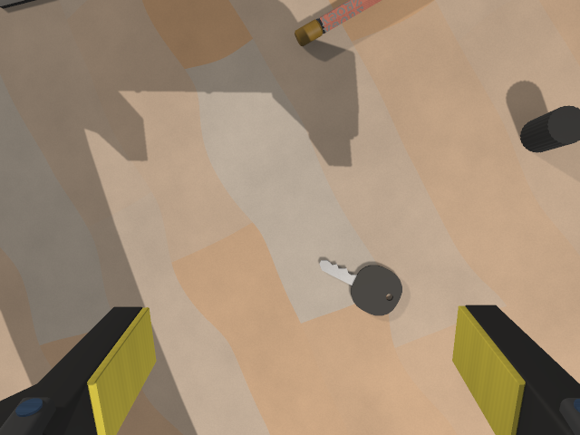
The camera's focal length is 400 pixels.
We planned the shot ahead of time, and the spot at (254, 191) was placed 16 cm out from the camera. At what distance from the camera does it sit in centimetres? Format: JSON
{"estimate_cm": 16}

